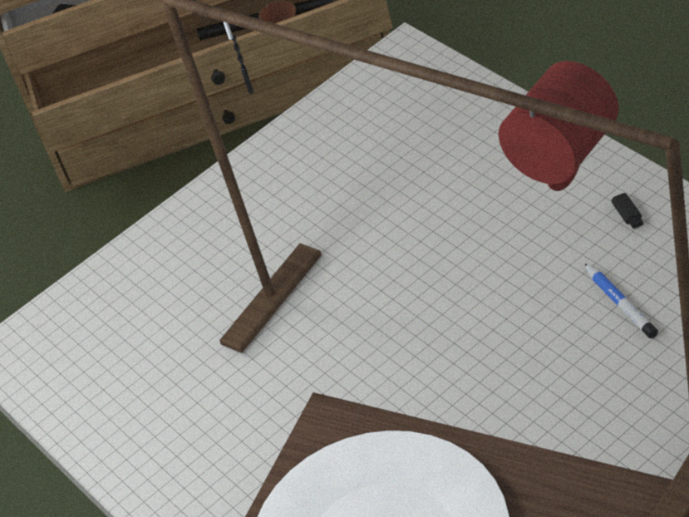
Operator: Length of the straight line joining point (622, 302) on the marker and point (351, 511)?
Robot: 0.37 meters or so.
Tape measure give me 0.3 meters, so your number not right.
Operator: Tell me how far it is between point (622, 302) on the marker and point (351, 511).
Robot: From what you told me, 0.3 meters.
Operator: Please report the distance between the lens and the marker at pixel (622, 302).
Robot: Depth: 1.49 meters.
